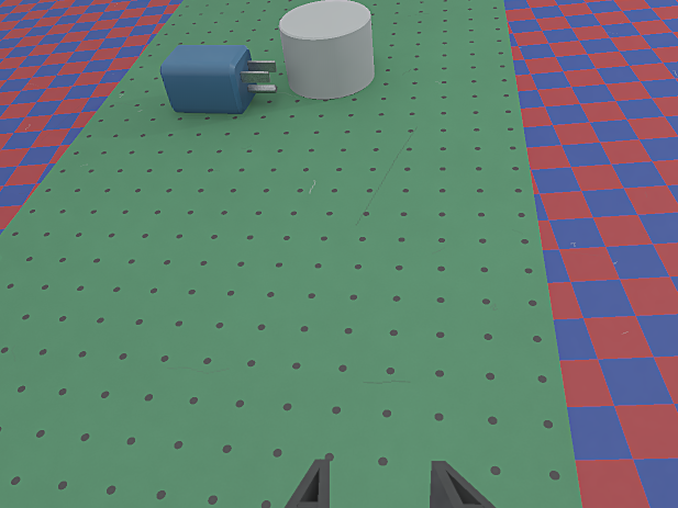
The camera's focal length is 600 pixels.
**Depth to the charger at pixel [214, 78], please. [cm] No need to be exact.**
34 cm

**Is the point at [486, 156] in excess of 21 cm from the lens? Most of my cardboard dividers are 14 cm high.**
yes

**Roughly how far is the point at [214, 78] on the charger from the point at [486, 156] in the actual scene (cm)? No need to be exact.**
16 cm

